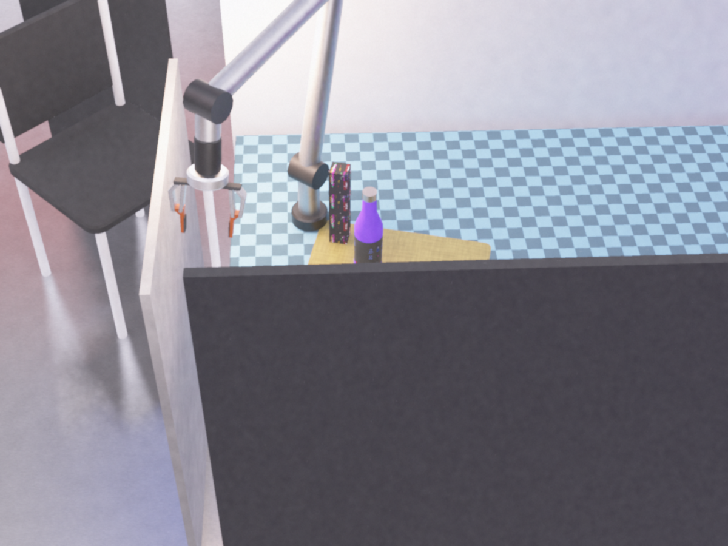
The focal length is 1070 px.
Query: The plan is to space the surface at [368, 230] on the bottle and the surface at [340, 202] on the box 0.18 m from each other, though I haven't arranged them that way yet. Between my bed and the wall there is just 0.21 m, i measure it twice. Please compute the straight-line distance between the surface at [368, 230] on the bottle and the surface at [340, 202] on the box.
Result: 0.13 m.
